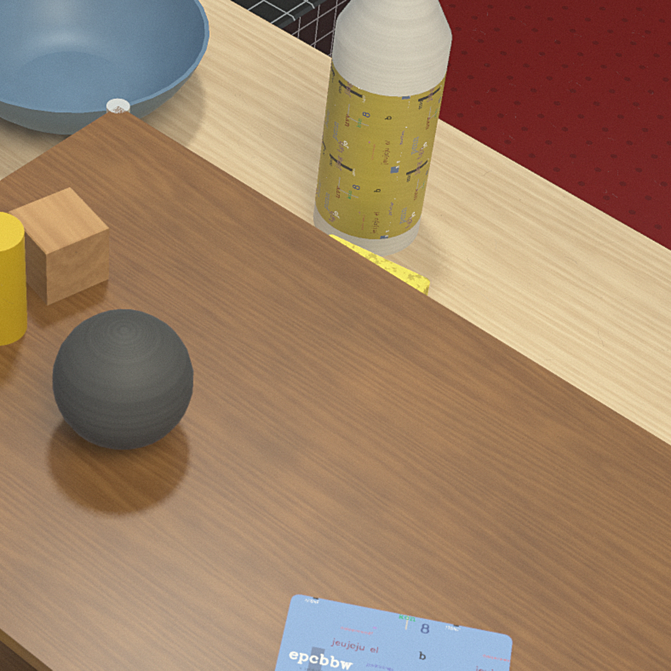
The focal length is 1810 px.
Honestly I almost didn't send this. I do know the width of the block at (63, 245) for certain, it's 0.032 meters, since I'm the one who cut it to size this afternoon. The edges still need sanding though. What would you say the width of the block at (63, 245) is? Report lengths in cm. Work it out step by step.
Actual size: about 3.2 cm (given)
Answer: 3.2 cm
